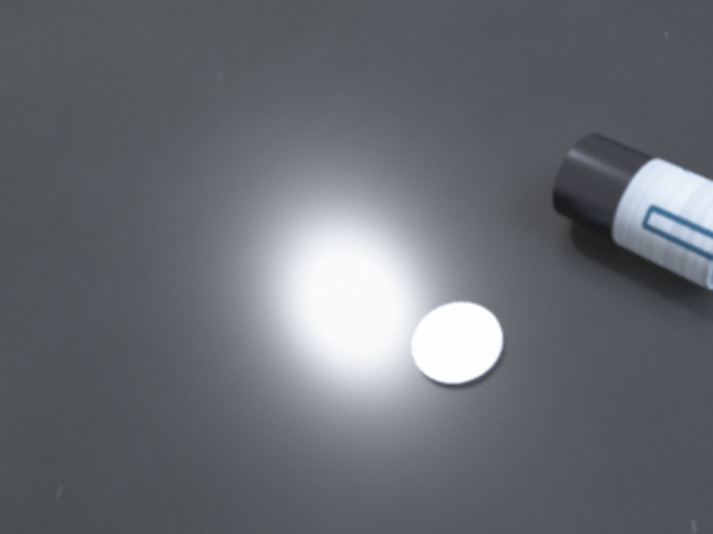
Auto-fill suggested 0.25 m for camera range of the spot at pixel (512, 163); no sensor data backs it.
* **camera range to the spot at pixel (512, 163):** 0.259 m
